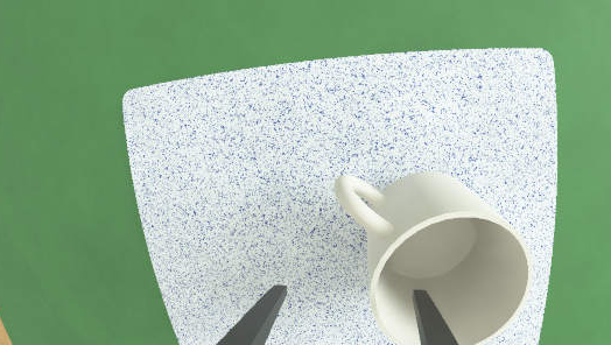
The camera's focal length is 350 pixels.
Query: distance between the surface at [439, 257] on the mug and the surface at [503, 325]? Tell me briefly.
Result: Roughly 3.7 inches.
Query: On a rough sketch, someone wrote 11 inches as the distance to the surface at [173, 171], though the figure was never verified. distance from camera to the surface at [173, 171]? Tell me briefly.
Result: 10.9 inches.
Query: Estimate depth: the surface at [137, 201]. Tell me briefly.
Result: Estimated at 11.4 inches.
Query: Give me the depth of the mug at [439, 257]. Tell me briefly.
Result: I'd say 10 inches.
